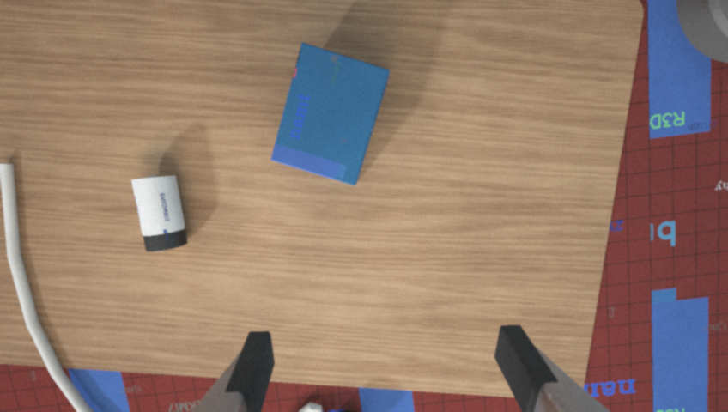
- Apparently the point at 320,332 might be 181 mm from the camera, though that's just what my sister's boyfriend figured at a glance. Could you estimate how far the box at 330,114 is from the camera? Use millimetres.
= 191
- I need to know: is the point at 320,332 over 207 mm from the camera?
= Yes
